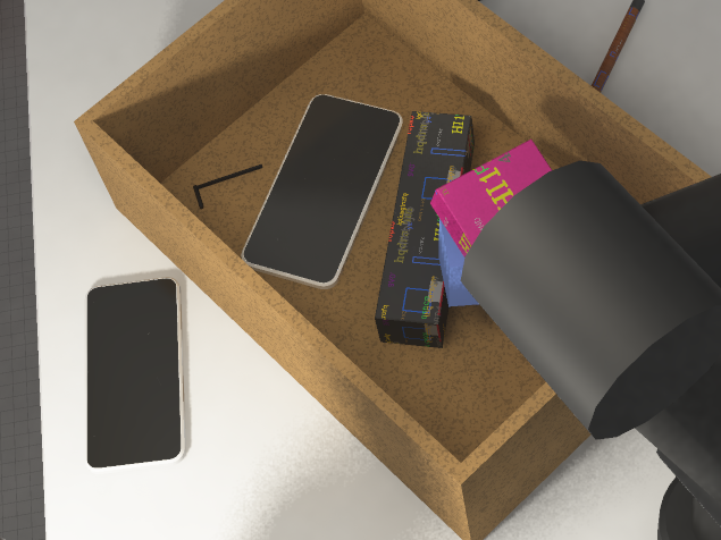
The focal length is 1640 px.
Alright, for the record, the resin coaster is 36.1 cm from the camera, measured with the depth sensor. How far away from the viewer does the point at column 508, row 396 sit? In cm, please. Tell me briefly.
Measured from the camera, the point at column 508, row 396 is 112.2 cm away.

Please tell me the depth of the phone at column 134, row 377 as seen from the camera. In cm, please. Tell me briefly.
The depth of the phone at column 134, row 377 is 115.7 cm.

